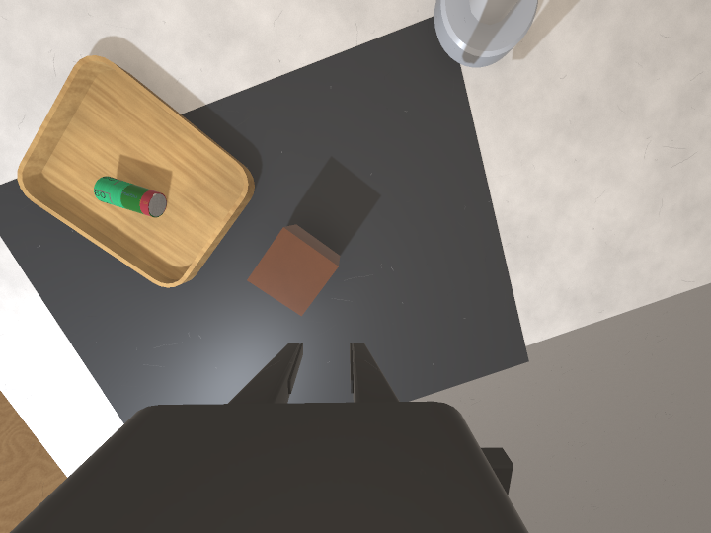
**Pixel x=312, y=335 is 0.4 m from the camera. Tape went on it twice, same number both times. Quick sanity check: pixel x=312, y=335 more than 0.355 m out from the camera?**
yes

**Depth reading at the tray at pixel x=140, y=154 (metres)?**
~0.334 m

